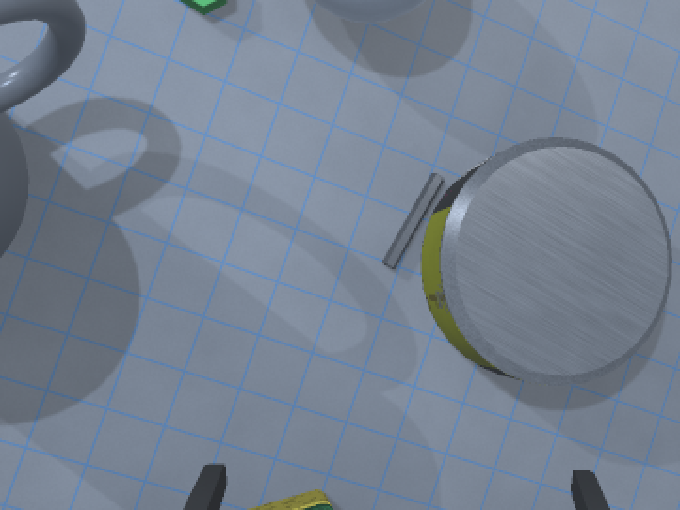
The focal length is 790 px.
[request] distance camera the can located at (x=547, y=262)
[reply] 26.1 cm.
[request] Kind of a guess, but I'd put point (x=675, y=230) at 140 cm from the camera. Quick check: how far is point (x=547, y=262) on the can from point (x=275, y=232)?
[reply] 9.5 cm.
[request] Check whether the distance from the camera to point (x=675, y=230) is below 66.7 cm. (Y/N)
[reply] Y.
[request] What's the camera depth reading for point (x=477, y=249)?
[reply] 25.7 cm.
